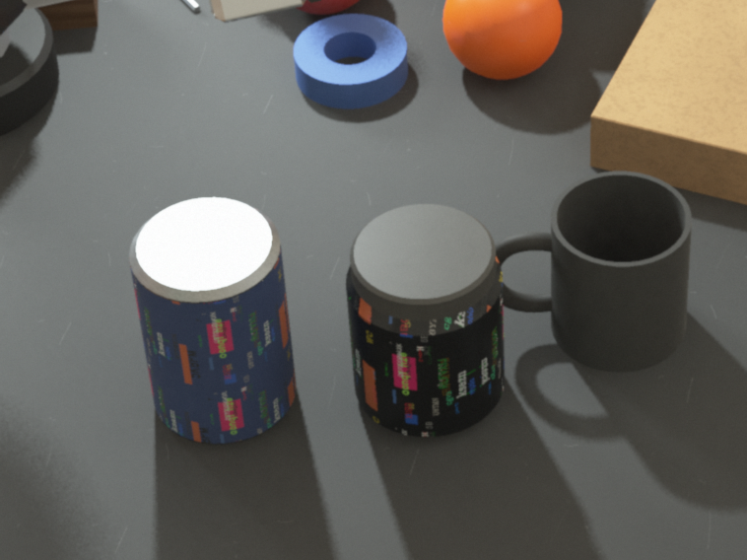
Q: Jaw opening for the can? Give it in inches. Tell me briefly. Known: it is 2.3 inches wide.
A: 2.3 inches wide.
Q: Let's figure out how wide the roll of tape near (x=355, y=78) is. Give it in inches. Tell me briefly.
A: 2.1 inches wide.
